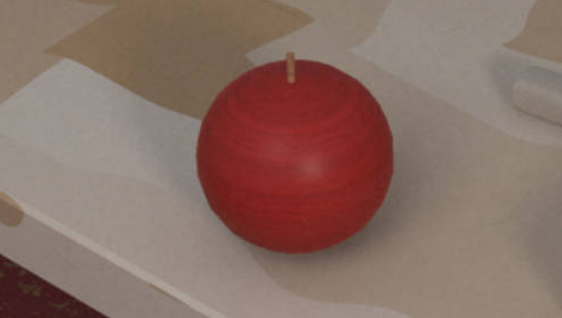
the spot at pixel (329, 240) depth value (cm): 81.1
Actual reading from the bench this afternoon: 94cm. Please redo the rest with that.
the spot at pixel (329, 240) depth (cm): 94
